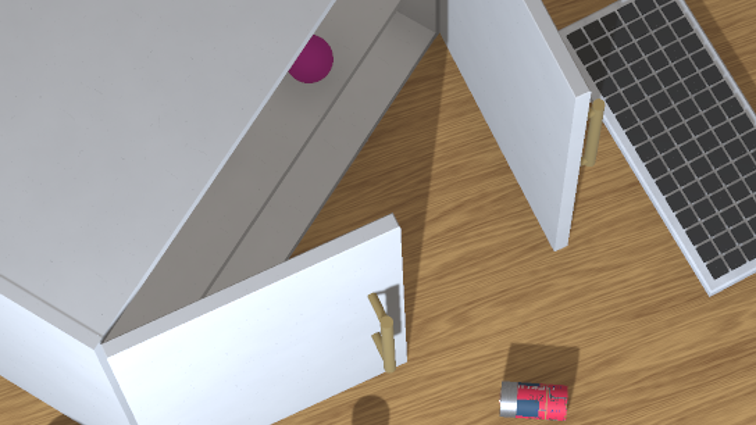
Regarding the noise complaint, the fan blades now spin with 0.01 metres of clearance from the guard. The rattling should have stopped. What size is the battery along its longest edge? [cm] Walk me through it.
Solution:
Distance ≈ 224.3 cm
Edges: (499, 398), (565, 403)
Apparent size = sqrt((565 - 499)^2 + (403 - 398)^2) = 66 px
Focal length ≈ 2450 px
True size = distance * apparent size / focal length = 224.3 * 66 / 2450 = 6.0 cm
